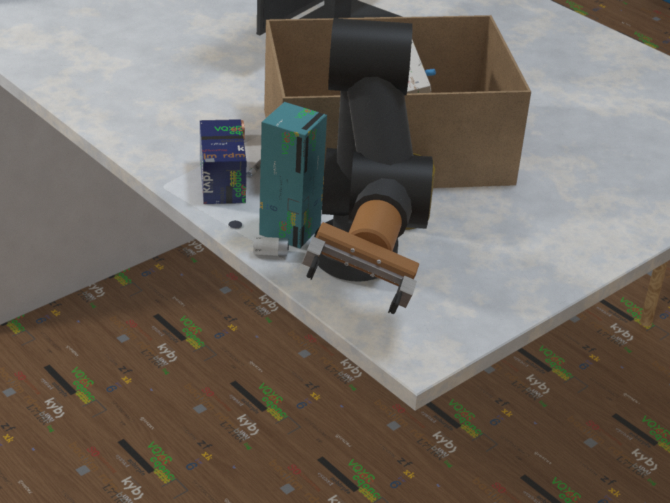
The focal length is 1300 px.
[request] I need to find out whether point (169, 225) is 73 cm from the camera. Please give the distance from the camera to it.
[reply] 322 cm.
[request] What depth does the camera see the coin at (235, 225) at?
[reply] 195 cm.
